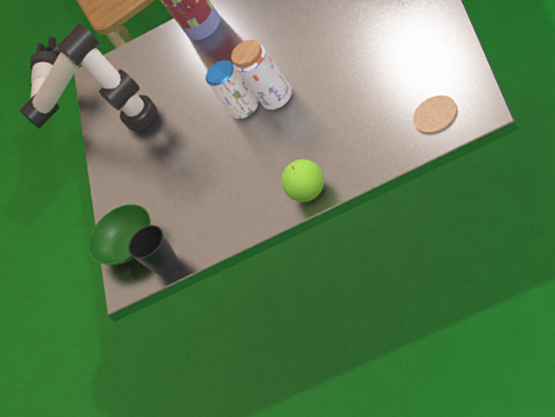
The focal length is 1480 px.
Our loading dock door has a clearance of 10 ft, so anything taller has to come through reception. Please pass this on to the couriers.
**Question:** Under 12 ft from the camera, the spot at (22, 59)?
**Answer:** No

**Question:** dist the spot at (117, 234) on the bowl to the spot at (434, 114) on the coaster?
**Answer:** approx 2 ft

